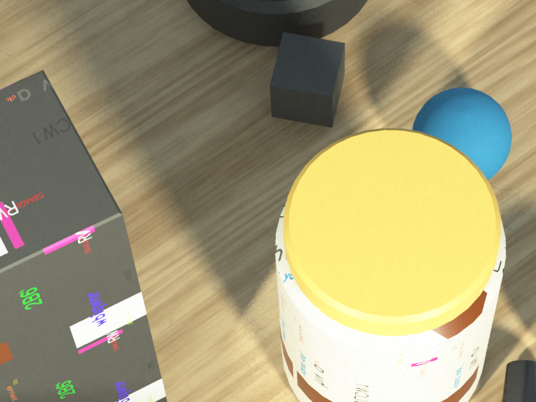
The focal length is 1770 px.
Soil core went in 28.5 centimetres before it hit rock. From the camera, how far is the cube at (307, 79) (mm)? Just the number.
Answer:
759
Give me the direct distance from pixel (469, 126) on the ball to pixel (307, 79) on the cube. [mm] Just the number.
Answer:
76
